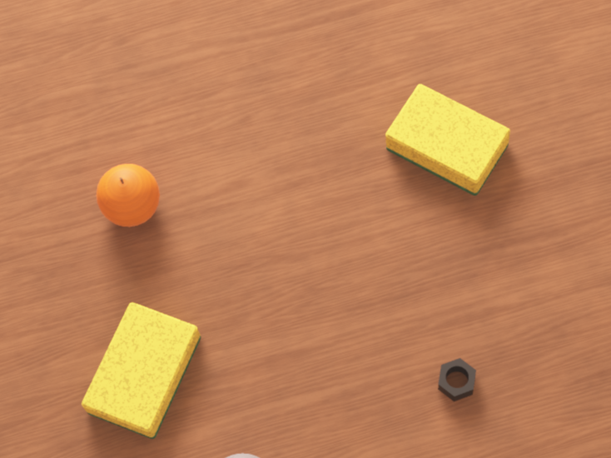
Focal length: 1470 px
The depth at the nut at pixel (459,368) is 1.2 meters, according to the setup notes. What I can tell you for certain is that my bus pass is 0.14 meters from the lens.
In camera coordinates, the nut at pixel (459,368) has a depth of 1.2 meters.
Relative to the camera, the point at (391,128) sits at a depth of 1.3 meters.
